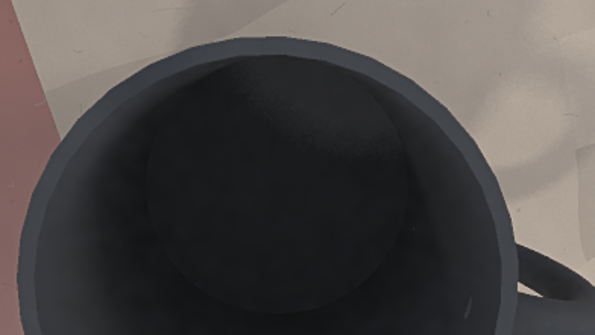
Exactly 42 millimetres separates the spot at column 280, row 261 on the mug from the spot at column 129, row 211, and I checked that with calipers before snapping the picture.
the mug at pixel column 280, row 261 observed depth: 188 millimetres
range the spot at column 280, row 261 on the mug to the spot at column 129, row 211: 42 millimetres
